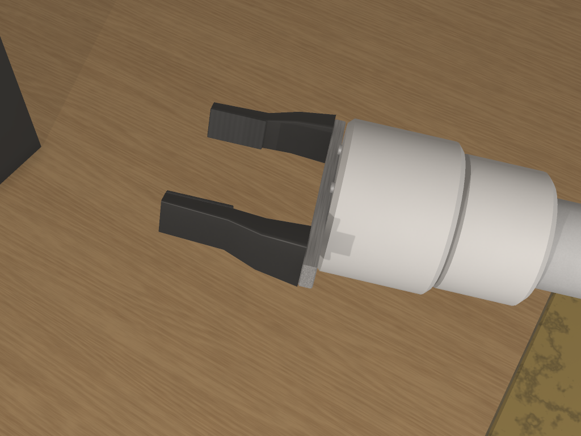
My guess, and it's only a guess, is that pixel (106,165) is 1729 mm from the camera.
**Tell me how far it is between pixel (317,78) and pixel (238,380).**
894 mm

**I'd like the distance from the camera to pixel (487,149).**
1866 mm

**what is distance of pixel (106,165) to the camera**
1802 mm

